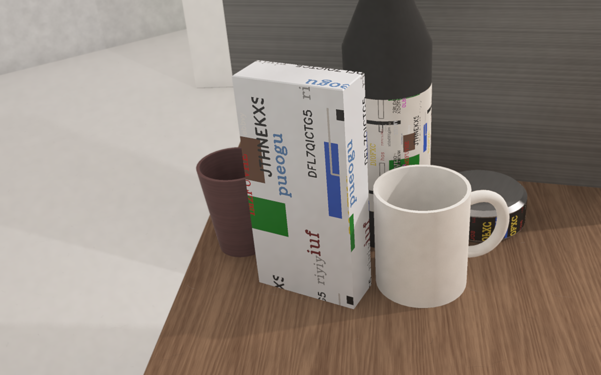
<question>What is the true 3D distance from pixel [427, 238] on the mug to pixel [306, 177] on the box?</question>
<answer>approximately 10.5 cm</answer>
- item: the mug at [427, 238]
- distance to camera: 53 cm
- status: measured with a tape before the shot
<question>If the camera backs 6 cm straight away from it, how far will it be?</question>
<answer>59 cm</answer>
